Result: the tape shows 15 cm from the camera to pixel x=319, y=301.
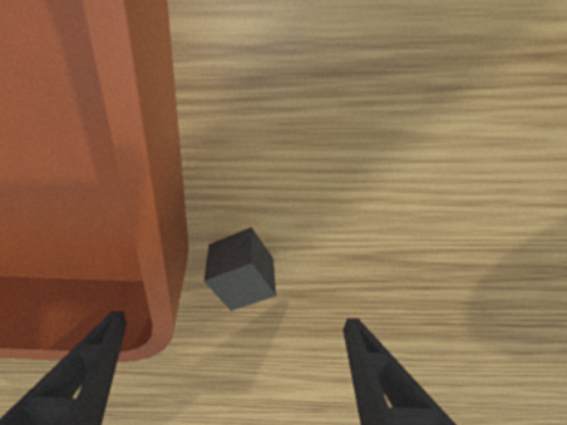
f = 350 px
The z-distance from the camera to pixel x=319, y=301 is 15 cm.
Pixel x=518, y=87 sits 10 cm from the camera.
